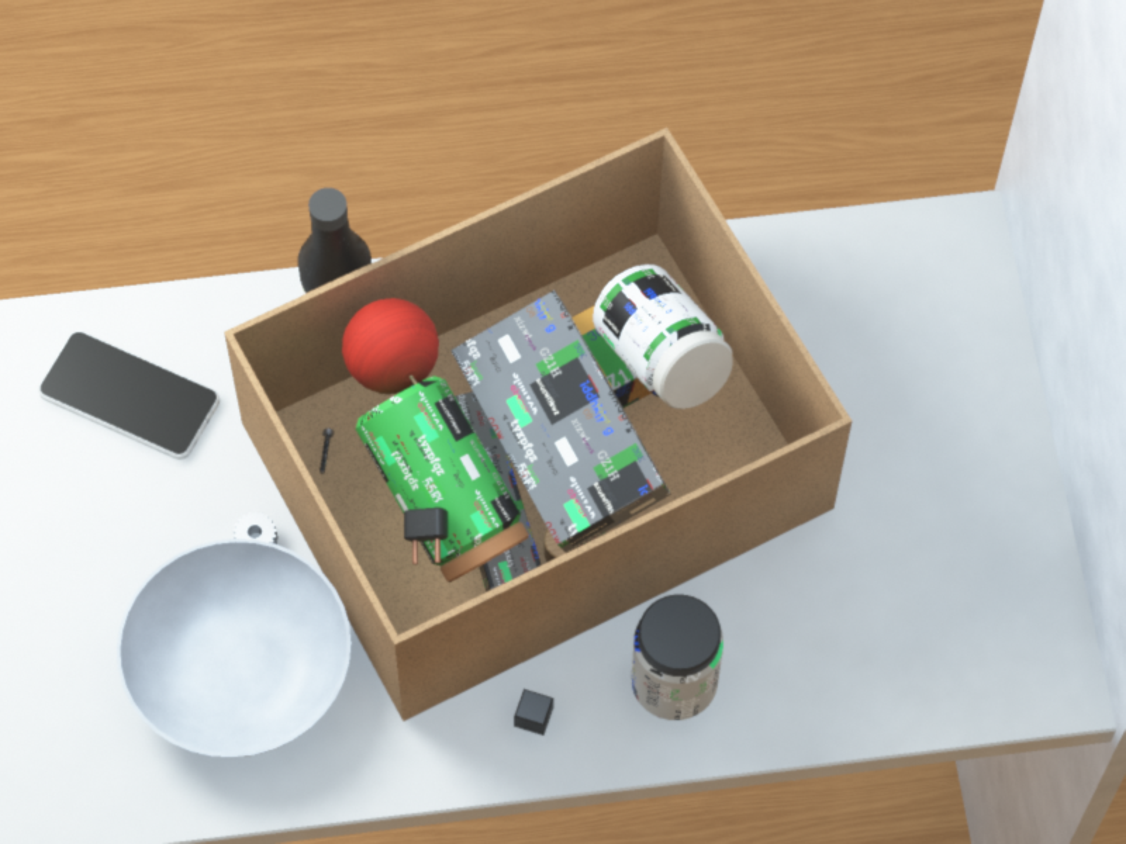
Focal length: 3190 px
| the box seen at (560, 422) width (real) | 0.1 m. |
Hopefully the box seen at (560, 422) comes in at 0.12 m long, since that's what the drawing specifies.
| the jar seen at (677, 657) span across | 0.07 m. |
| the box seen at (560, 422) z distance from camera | 2.54 m. |
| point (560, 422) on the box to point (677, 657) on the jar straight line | 0.21 m. |
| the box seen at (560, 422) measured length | 0.19 m. |
